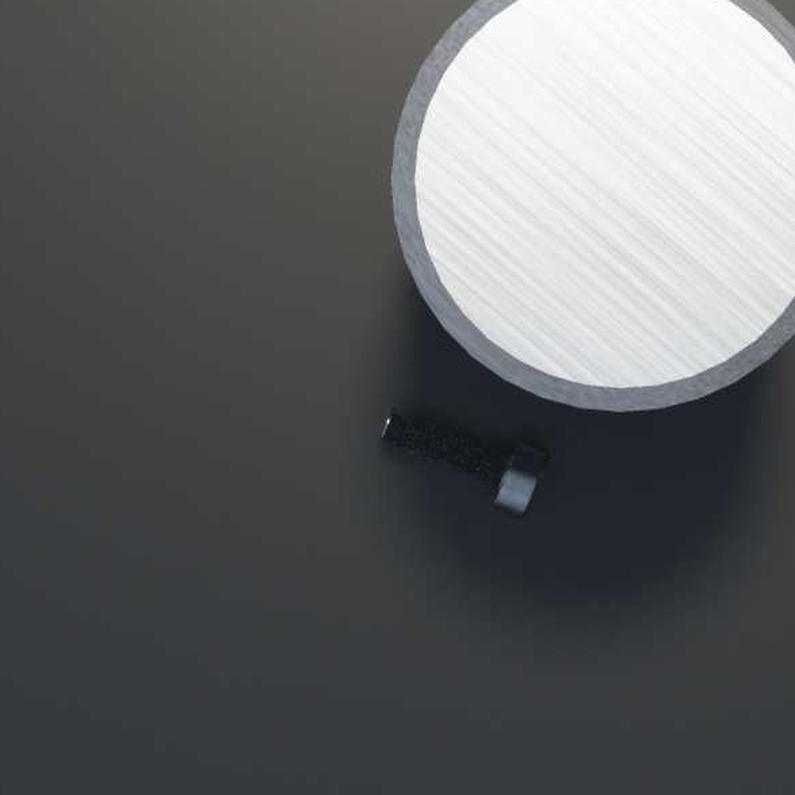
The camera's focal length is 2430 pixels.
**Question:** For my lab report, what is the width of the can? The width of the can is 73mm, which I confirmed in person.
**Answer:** From what you told me, 73mm.

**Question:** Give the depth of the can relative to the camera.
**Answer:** 382mm.

